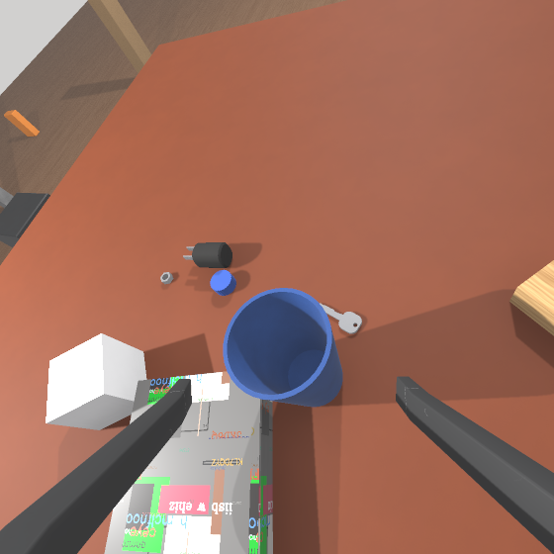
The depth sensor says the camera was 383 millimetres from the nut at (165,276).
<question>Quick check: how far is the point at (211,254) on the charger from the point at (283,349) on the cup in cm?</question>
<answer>13.3</answer>
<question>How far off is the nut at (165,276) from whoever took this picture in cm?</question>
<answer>38.3</answer>
